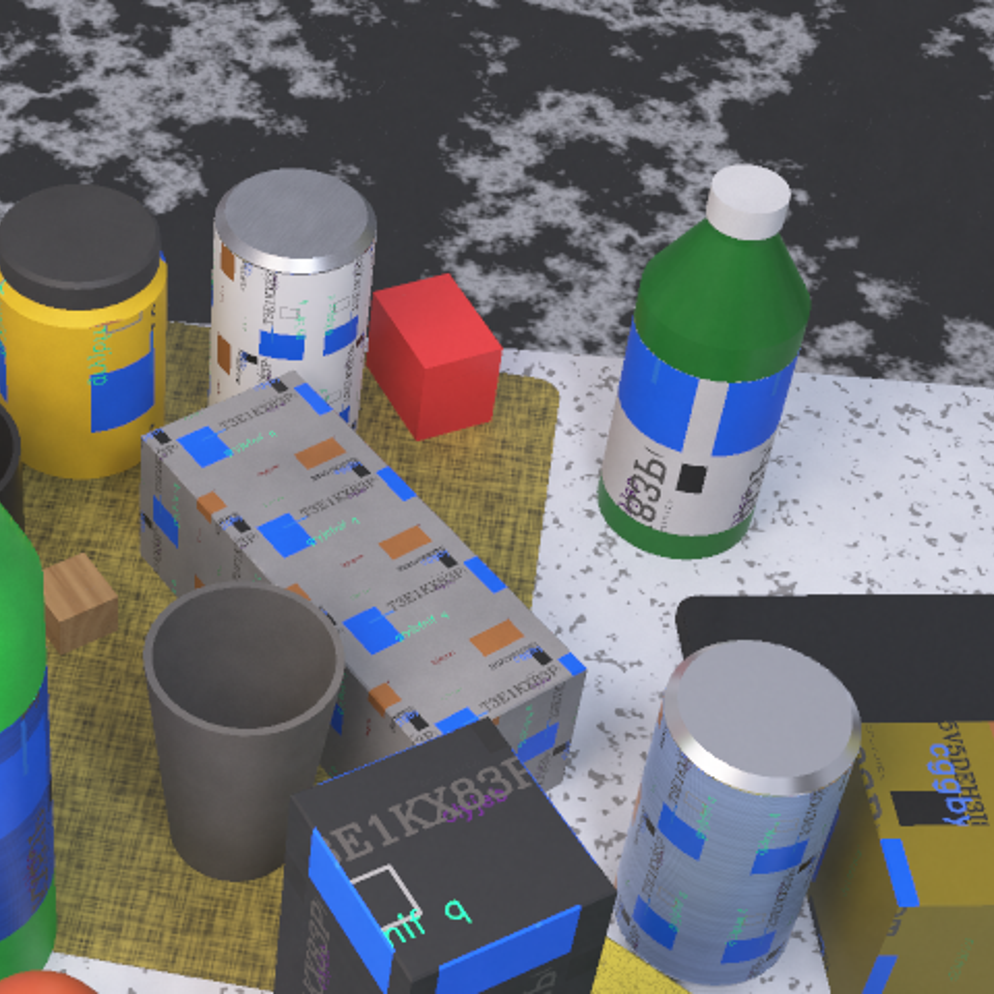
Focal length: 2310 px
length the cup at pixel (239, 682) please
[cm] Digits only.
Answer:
11
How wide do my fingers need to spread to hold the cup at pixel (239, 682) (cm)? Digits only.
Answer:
6.2
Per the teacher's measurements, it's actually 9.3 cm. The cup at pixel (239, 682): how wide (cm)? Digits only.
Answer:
9.3
